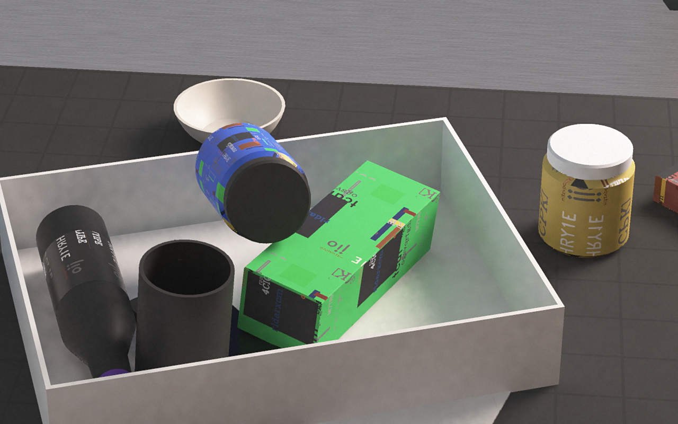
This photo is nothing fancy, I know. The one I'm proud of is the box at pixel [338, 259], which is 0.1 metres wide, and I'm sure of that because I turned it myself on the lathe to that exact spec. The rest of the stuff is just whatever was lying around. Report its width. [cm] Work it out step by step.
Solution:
True size ≈ 10.0 cm (given)
So the width is 10.0 cm.
